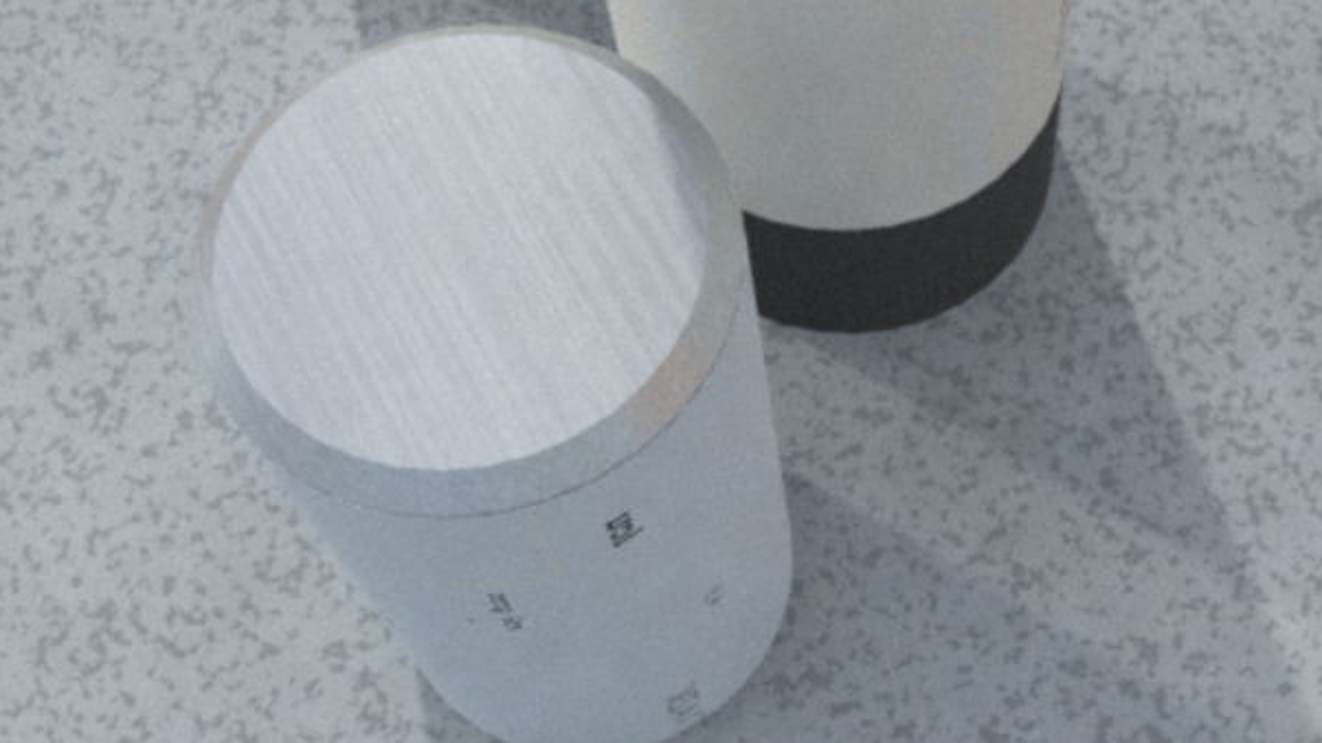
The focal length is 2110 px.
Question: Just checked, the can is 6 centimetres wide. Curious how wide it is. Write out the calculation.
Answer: Real size = 6.0 cm (from the question)
So the width is 6.0 cm.
